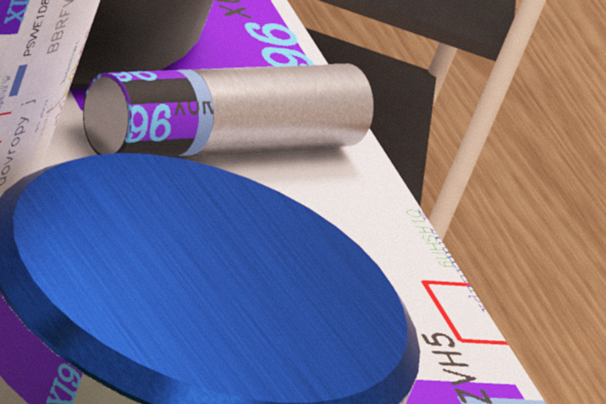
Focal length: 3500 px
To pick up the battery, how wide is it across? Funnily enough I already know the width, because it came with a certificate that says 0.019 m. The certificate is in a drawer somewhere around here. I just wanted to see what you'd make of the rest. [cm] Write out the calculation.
Physical size = 1.9 cm (as stated)
So the width is 1.9 cm.
